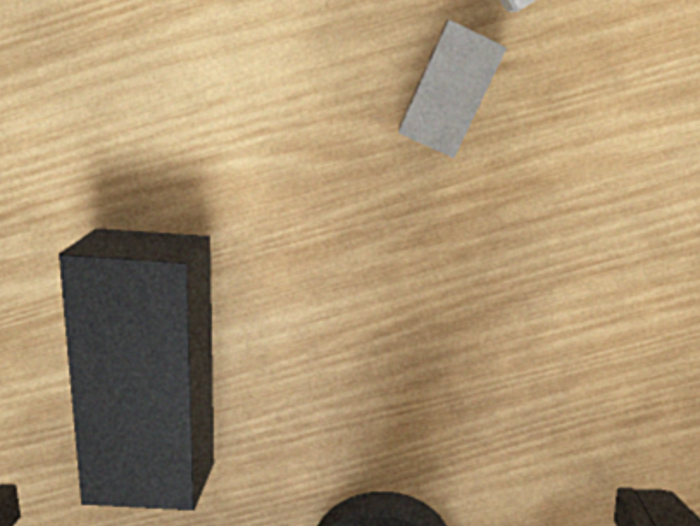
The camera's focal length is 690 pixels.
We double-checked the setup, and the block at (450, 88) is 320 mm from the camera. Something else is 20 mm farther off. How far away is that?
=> That comes to 340 mm.
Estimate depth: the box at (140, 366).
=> The depth is 356 mm.
